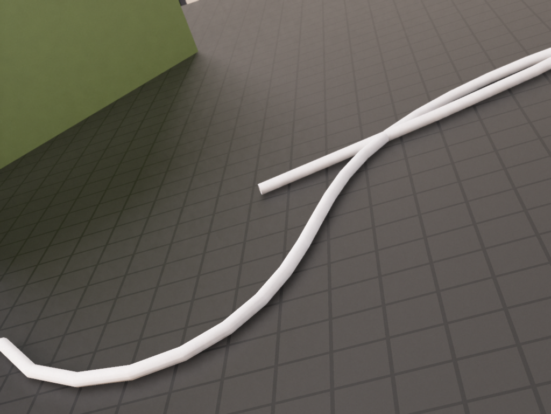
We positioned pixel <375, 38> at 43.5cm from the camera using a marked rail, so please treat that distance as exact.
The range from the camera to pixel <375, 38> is 43.5cm.
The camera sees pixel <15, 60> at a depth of 45.6cm.
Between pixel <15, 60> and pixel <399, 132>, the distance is 24.5cm.
